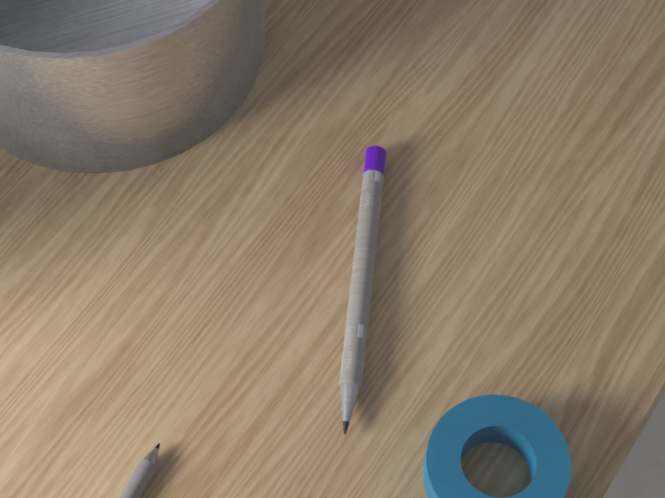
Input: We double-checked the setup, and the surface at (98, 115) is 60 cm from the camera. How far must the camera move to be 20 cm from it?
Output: 40 cm
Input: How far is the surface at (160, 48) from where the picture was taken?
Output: 57.3 cm
